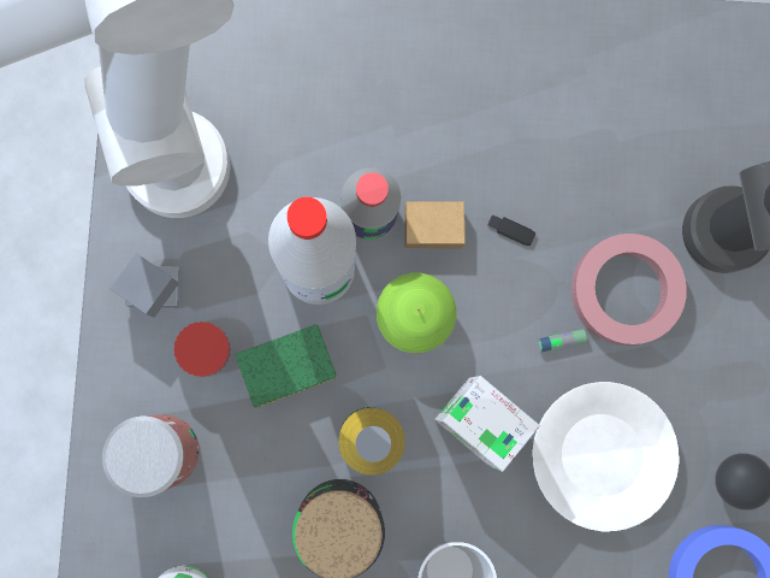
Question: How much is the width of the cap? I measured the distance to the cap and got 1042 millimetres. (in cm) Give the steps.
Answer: Depth ≈ 104.2 cm, as given
Endpoints: (174, 355), (229, 344)
Size in pixels = sqrt((229 - 174)^2 + (355 - 344)^2) = 56 px
Focal length ≈ 1010 px
Actual size = depth * size in pixels / focal length = 104.2 * 56 / 1010 = 5.8 cm
